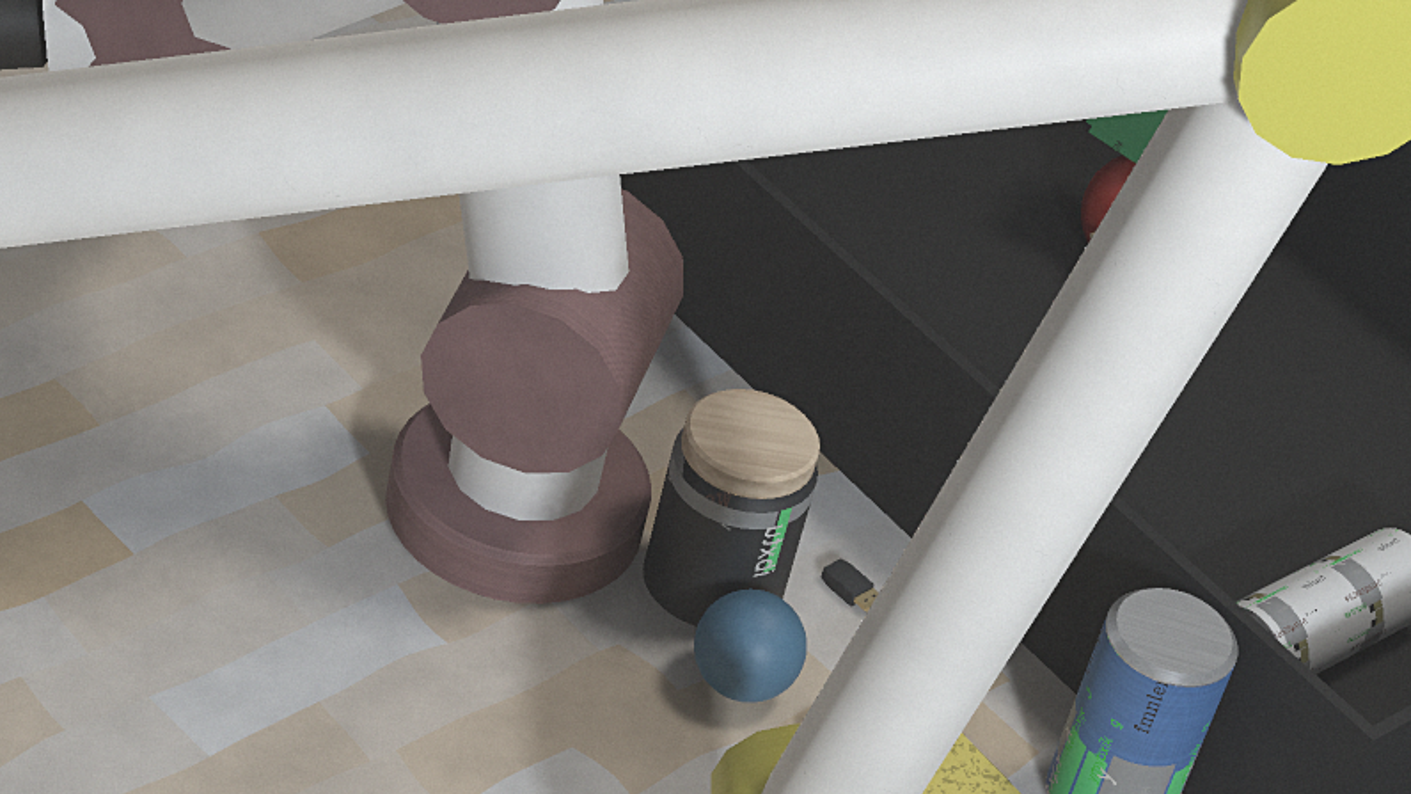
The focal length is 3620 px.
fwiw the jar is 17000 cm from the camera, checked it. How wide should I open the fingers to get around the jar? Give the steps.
17000 cm can't be right, so I'll go by the picture.
Depth: about 180.8 cm
Edges: (663, 492), (802, 527)
Span in pixels = sqrt((802 - 663)^2 + (527 - 492)^2) = 143 px
Actual span = depth * span in pixels / focal length = 180.8 * 143 / 3620 = 7.1 cm
